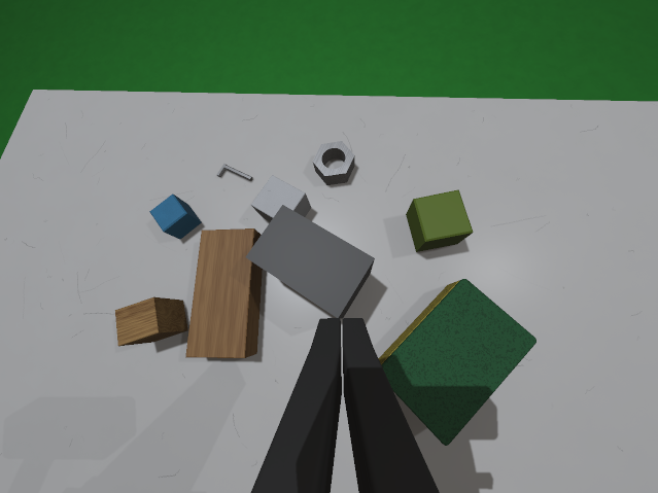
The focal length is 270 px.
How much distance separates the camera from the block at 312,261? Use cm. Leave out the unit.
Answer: 20.5
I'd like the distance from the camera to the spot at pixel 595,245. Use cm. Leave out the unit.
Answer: 25.3
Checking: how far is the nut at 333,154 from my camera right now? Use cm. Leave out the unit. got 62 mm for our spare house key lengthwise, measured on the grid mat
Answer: 29.7
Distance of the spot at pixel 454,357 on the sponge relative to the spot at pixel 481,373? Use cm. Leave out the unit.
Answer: 2.1
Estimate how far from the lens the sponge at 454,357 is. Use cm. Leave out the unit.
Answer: 20.5
